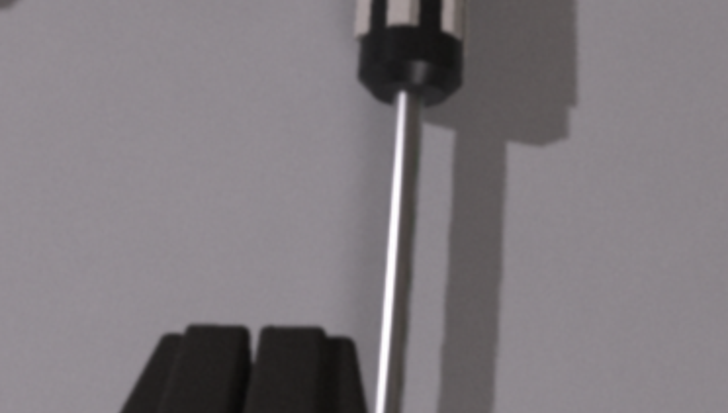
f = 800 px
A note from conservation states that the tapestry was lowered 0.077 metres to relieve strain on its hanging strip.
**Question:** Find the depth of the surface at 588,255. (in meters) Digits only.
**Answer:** 0.161

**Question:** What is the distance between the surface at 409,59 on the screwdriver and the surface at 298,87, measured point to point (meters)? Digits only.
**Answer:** 0.028

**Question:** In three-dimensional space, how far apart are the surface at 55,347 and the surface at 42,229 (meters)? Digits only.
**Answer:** 0.023

